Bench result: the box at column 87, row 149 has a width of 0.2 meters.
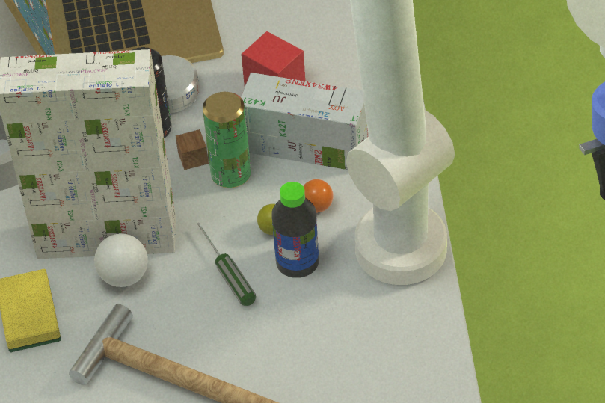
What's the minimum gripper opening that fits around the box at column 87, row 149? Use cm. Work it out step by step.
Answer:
Real size ≈ 20.0 cm (given)
So the width is 20.0 cm.
